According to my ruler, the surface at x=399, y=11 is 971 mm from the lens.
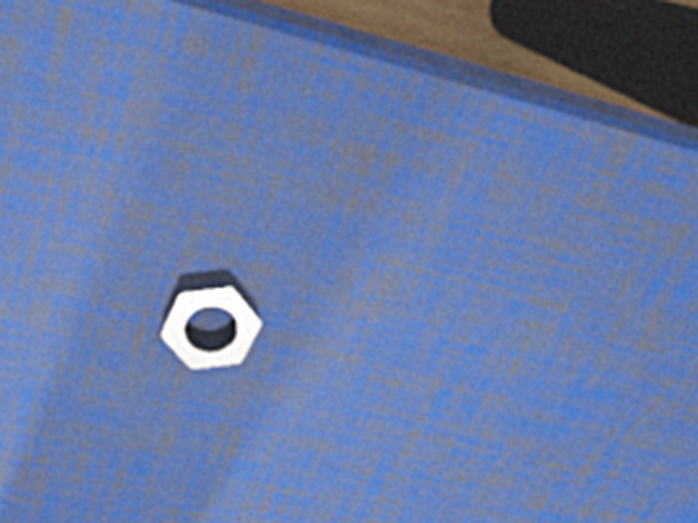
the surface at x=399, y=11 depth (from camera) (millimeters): 971
